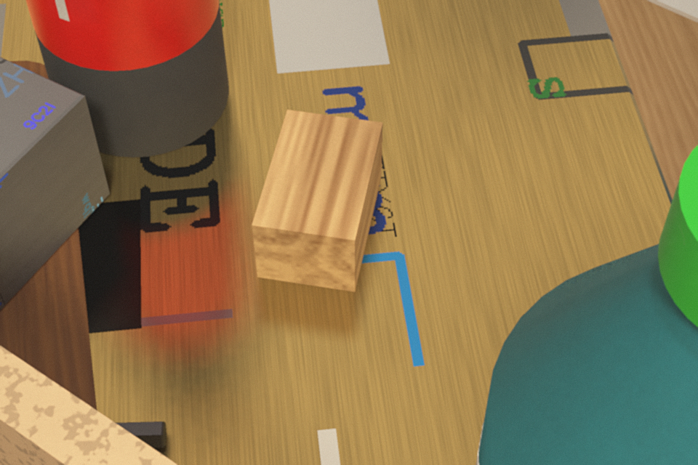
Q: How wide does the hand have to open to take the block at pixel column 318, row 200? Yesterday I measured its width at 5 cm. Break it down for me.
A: Real span ≈ 5.0 cm (your figure)
So the width is 5.0 cm.
